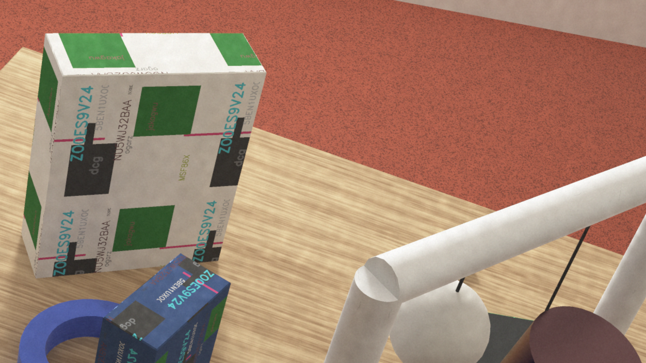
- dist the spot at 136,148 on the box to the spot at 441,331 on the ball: 0.401 m
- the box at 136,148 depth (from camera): 0.956 m
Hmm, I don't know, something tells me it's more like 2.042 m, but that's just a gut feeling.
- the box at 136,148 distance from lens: 0.956 m
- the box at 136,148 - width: 0.175 m
